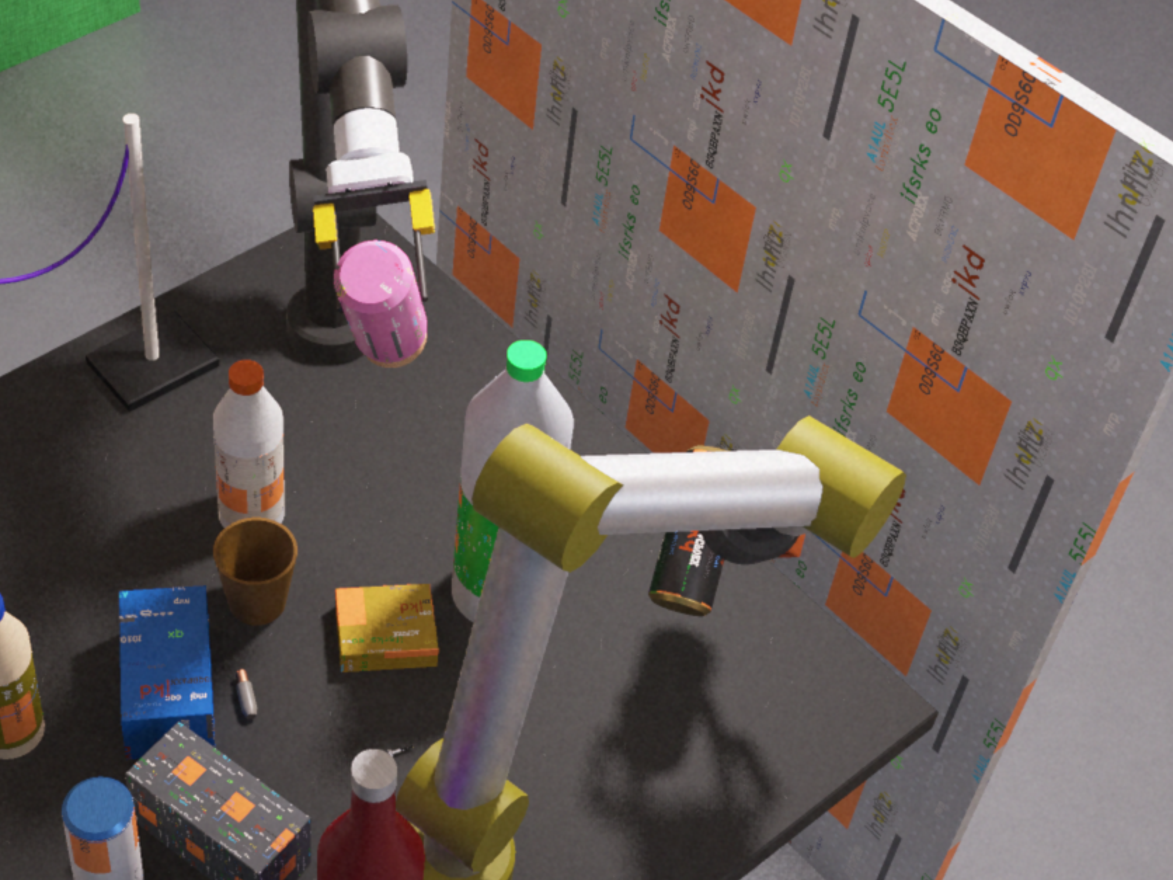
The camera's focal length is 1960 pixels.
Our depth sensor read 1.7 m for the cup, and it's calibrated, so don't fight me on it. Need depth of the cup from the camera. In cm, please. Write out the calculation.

Distance from the camera ≈ 170.0 cm, as given
No estimate is needed, so the answer is 170.0 cm.
